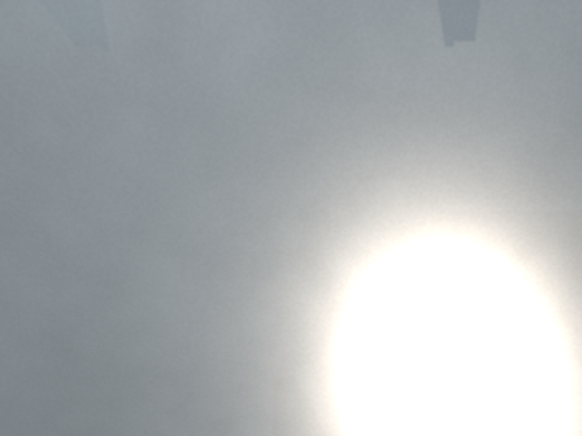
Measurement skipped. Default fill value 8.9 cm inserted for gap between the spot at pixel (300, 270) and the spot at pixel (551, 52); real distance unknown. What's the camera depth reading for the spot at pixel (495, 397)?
18.2 cm
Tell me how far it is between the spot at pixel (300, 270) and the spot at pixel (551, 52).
7.4 cm
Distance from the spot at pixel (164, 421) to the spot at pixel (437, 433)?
7.6 cm
